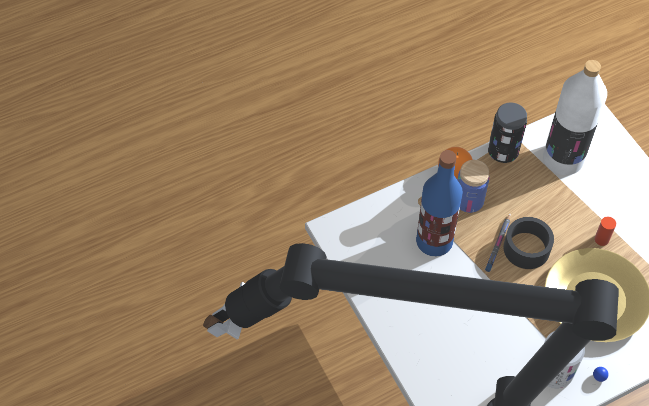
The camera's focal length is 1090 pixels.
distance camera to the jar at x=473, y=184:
2.18 m
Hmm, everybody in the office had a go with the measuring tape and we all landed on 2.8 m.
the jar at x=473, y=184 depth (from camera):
2.8 m
